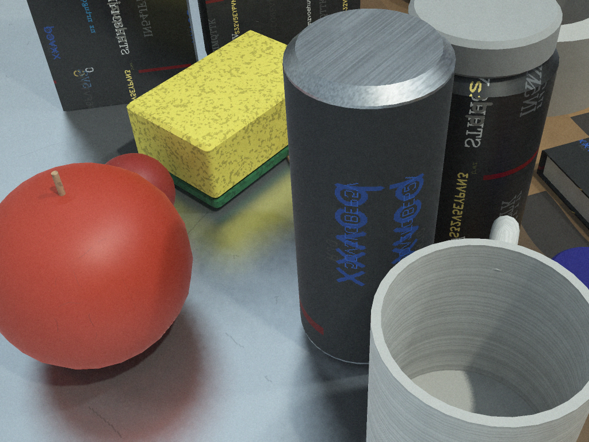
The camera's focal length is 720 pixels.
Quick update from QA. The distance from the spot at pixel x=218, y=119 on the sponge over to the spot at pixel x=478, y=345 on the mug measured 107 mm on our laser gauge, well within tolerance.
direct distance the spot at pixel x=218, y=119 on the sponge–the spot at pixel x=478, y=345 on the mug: 107 mm
